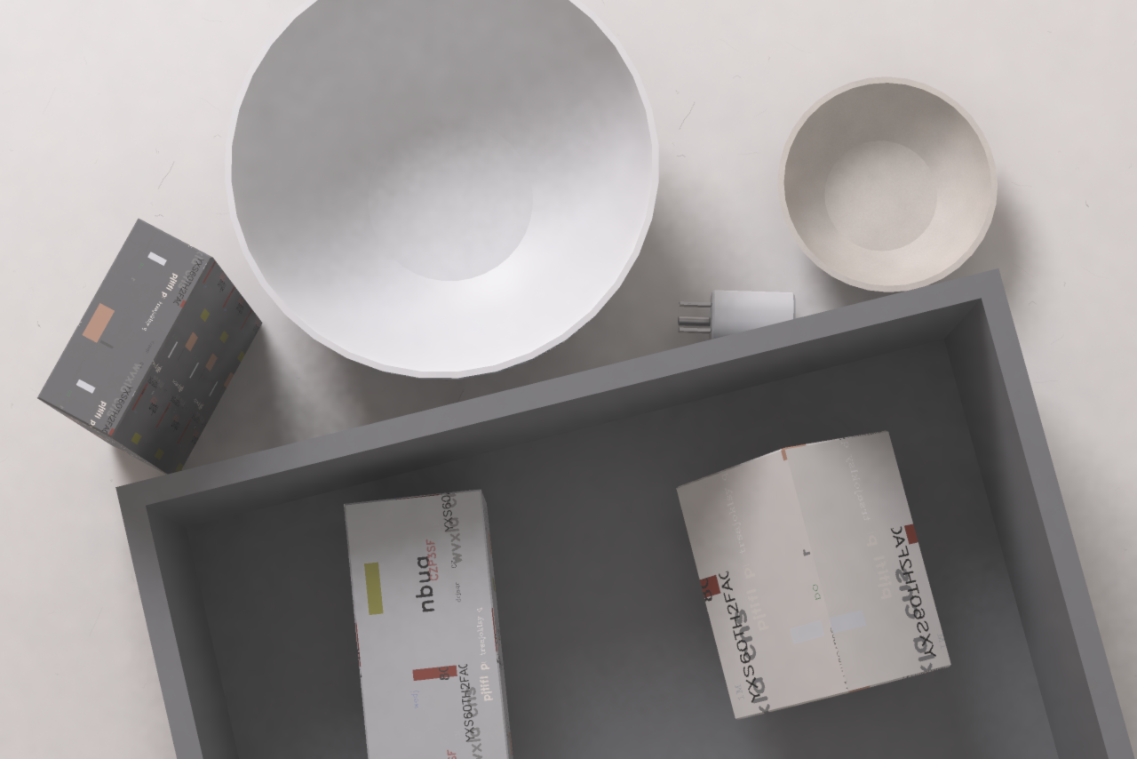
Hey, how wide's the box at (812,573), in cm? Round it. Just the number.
10
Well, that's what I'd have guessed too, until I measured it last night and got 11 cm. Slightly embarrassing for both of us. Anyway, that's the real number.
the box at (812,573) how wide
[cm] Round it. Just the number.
11
